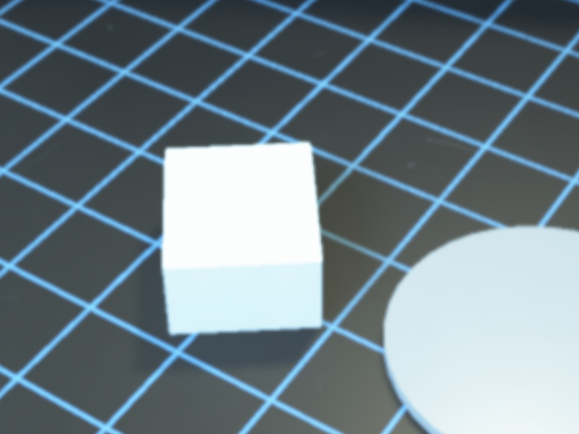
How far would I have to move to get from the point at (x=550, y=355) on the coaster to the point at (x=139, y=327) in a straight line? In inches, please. 4.8
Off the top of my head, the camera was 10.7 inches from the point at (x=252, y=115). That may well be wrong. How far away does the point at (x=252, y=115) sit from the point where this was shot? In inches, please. 19.1
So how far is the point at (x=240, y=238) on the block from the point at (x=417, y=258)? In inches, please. 2.5
